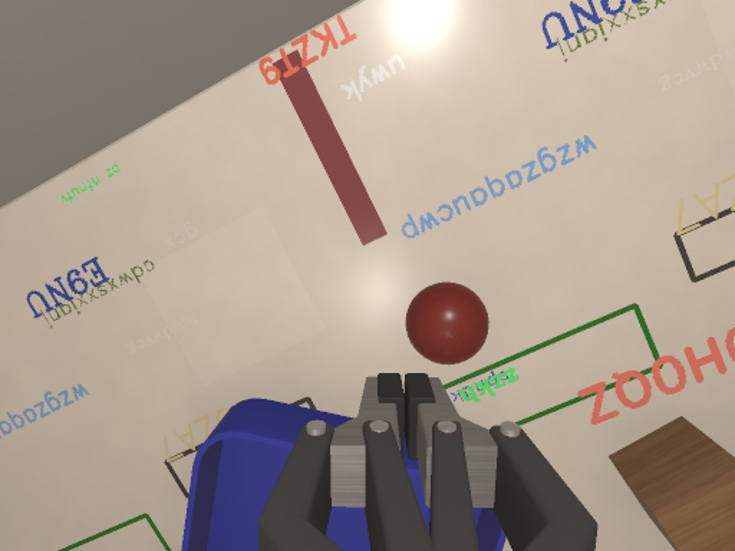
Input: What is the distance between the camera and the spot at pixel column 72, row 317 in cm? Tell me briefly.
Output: The distance from the camera to the spot at pixel column 72, row 317 is 26.8 cm.
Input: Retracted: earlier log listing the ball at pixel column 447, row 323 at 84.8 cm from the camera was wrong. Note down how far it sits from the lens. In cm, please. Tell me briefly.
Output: The ball at pixel column 447, row 323 sits 21.1 cm from the camera.
